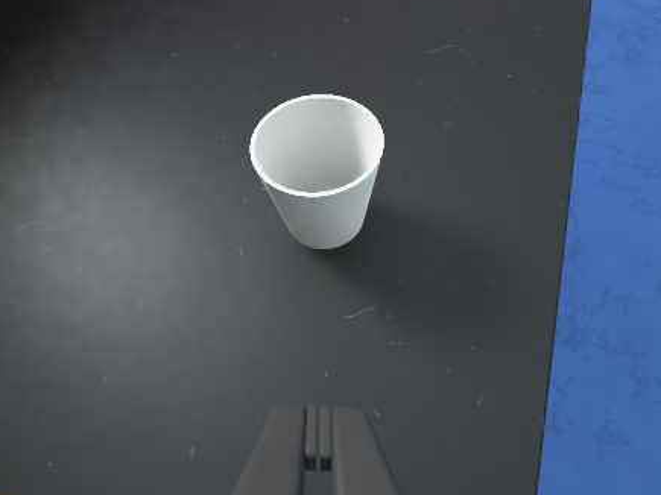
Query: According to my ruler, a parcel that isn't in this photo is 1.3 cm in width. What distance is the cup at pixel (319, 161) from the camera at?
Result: about 42.1 cm
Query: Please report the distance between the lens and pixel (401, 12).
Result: about 55.5 cm
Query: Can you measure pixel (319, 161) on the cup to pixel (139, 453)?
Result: about 24.7 cm
